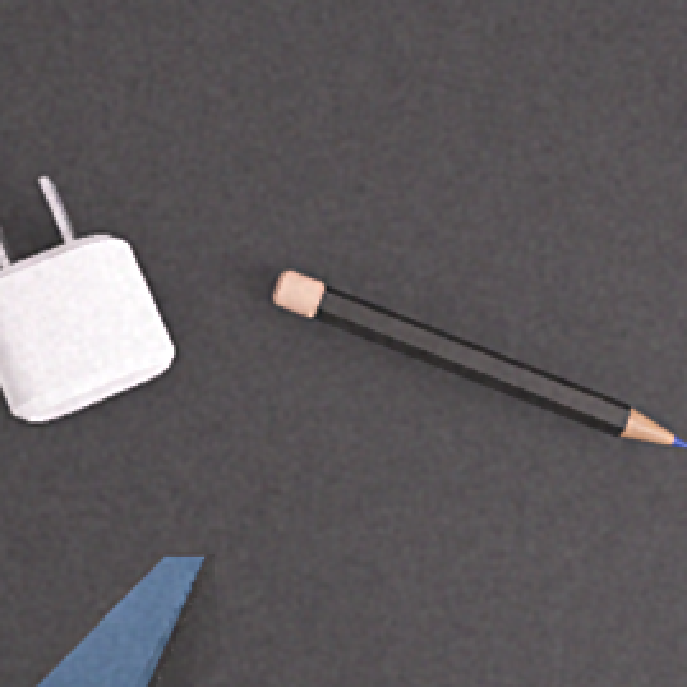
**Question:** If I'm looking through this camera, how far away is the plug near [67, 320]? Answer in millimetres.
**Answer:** 193 mm.

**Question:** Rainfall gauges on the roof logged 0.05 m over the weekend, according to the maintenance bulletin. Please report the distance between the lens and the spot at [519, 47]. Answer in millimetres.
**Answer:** 224 mm.

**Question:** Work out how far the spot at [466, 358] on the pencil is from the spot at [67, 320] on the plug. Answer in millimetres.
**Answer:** 78 mm.

